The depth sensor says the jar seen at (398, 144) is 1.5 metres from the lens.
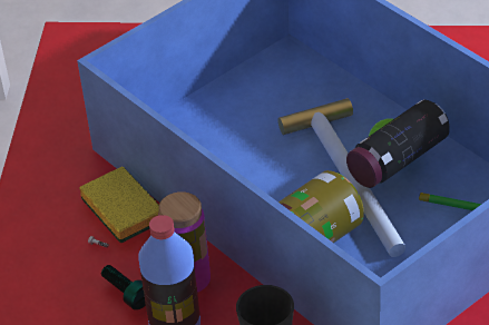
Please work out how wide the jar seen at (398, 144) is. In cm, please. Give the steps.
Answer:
Distance ≈ 150.0 cm, as given
Opposite edges: (385, 125), (411, 162)
Size in the image = sqrt((411 - 385)^2 + (162 - 125)^2) = 45 px
Focal length ≈ 1470 px
Real size = distance * size in the image / focal length = 150.0 * 45 / 1470 = 4.6 cm
